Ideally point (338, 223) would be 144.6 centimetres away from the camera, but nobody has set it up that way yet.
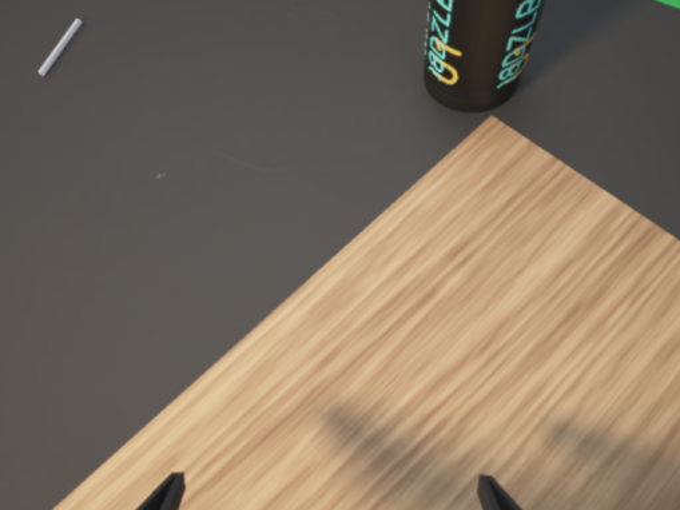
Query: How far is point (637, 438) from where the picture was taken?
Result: 16.7 centimetres
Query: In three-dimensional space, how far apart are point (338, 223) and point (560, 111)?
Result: 12 centimetres
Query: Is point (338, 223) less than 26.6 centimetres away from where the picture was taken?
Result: yes
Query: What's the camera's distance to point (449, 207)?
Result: 21.2 centimetres
